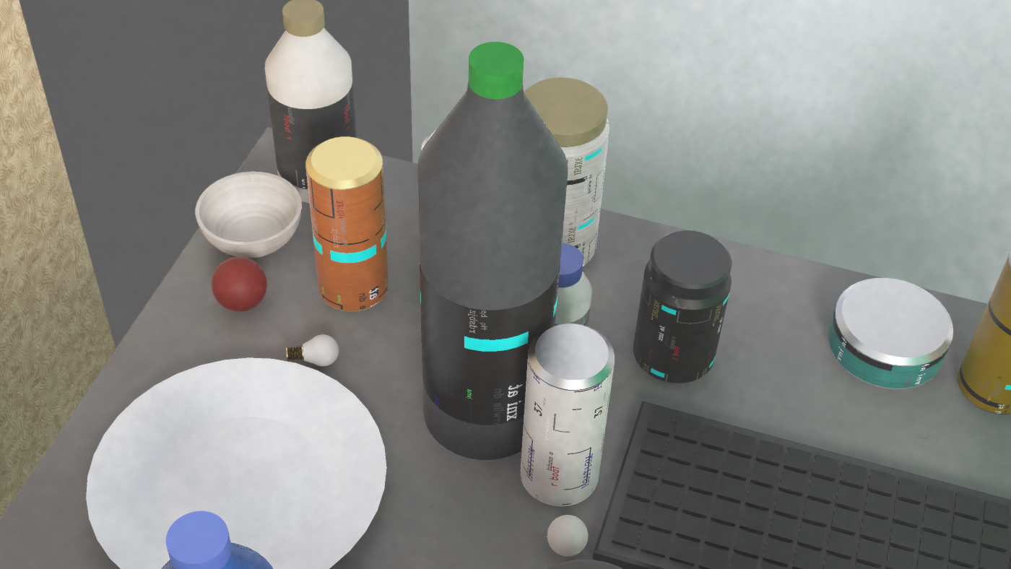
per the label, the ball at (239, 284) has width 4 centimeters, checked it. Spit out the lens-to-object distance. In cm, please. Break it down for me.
True span = 4.0 cm, as given
Endpoints: (211, 284), (266, 284)
Span in pixels = 266 - 211 = 55 px
Focal length ≈ 1370 px
Depth = focal length * true span / span in pixels = 1370 * 4.0 / 55 = 99.6 cm
